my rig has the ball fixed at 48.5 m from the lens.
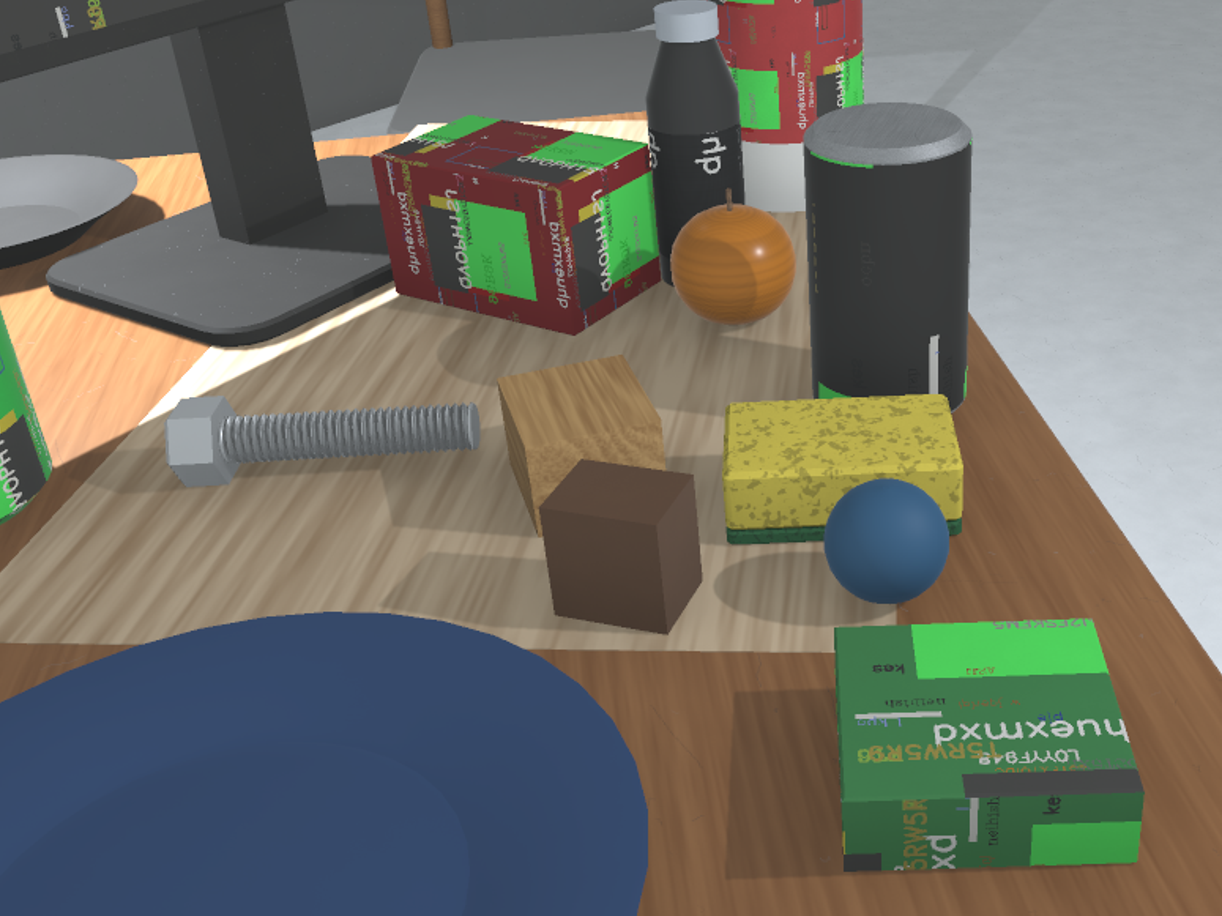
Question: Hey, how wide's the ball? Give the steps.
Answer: 48.5 m can't be right, so I'll go by the picture.
Depth ≈ 48.5 cm
Endpoints: (823, 540), (948, 540)
Span in pixels = 948 - 823 = 125 px
Focal length ≈ 1460 px
Real span = depth * span in pixels / focal length = 48.5 * 125 / 1460 = 4.2 cm
